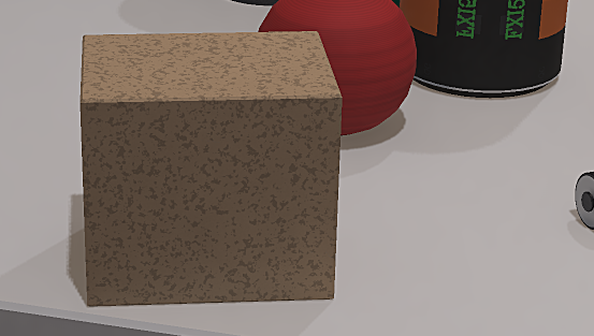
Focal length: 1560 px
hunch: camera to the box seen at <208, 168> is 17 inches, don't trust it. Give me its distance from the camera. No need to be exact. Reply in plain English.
19 inches or so.
